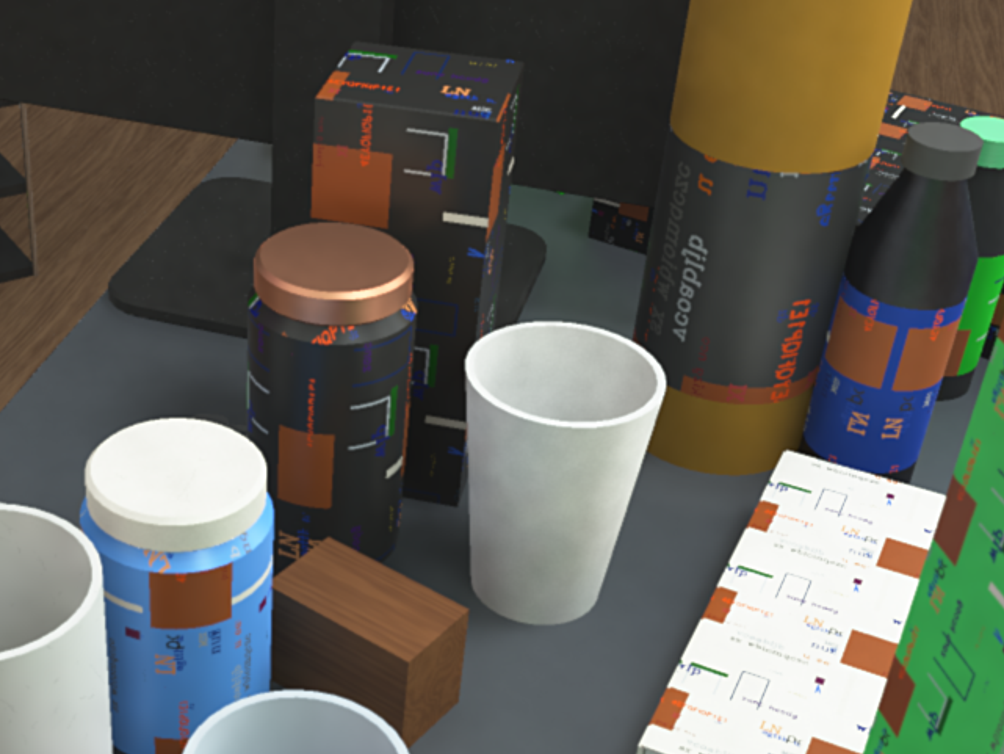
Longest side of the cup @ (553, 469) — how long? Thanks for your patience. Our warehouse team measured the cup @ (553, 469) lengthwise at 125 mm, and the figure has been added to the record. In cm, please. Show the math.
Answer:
Physical size ≈ 12.5 cm (as stated)
There's nothing to calculate: the length is 12.5 cm.
